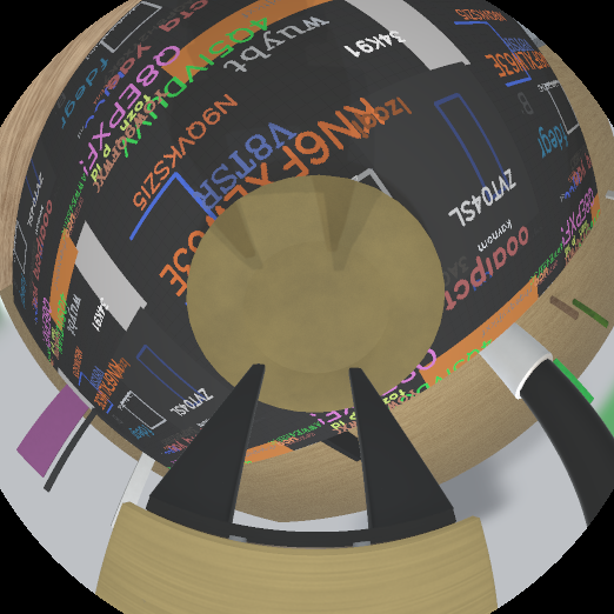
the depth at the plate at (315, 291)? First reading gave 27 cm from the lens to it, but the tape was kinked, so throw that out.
Approx. 16 cm

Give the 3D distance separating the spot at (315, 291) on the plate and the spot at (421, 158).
Approx. 12.8 cm

